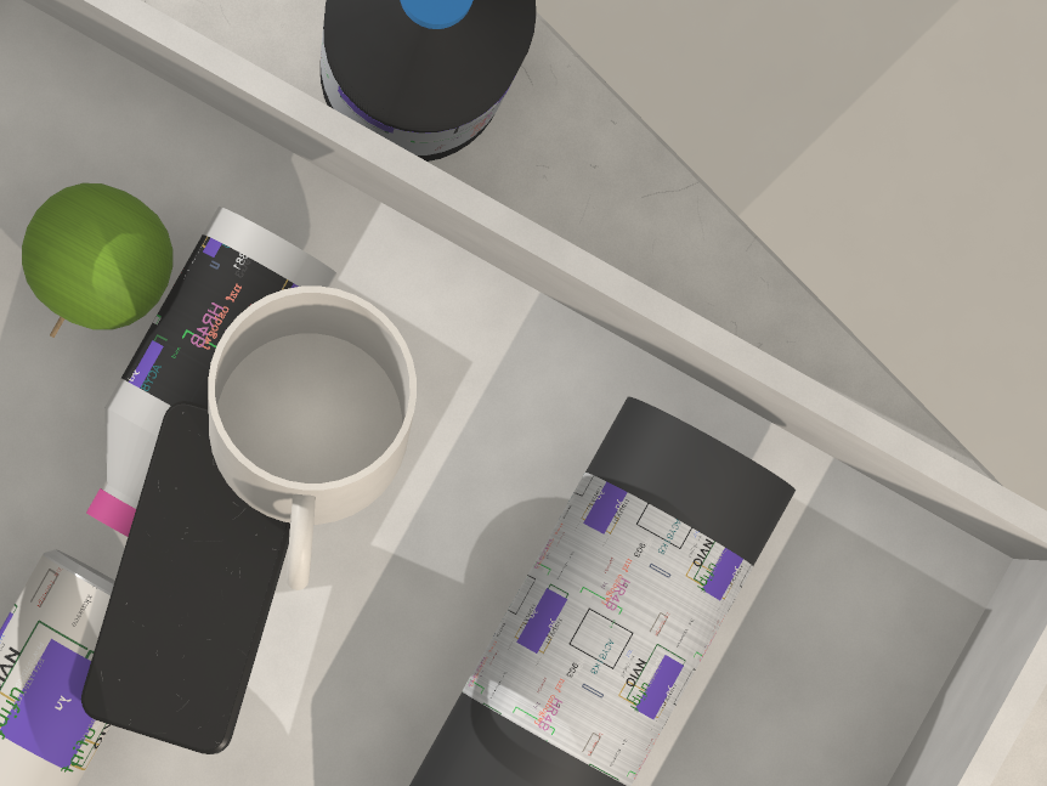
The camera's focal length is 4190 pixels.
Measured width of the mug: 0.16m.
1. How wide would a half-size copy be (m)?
0.08m
